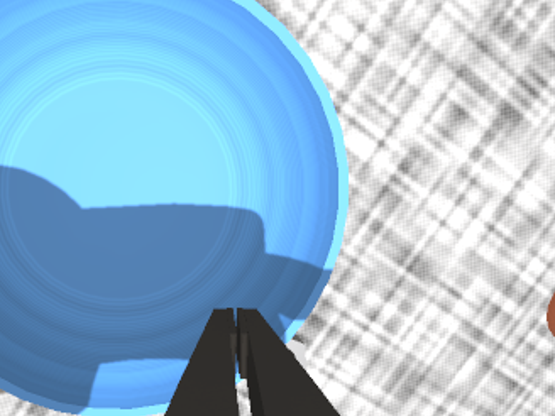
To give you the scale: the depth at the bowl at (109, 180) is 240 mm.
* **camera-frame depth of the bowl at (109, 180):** 240 mm
